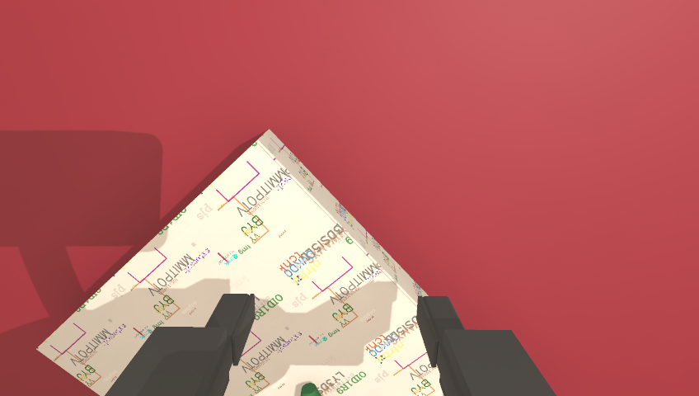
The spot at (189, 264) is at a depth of 7 inches.
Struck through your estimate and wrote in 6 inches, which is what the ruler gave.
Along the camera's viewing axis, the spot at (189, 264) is 6 inches out.
